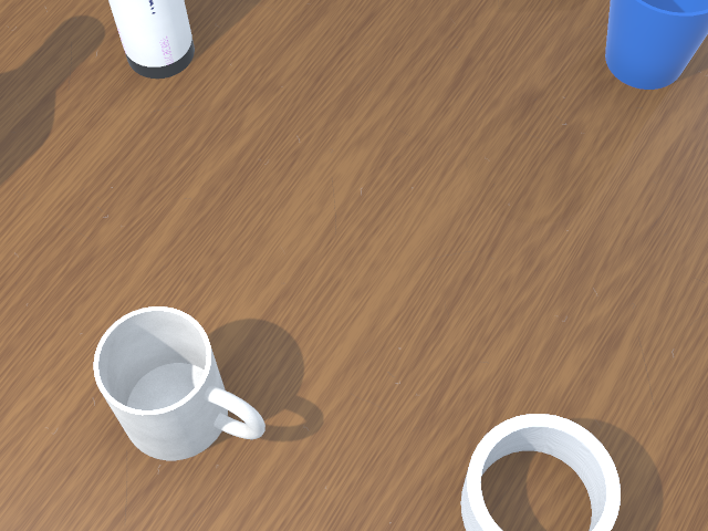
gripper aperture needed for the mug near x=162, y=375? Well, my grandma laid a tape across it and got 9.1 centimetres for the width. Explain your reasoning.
Physical size = 9.1 cm (from the question)
Answer: 9.1 cm
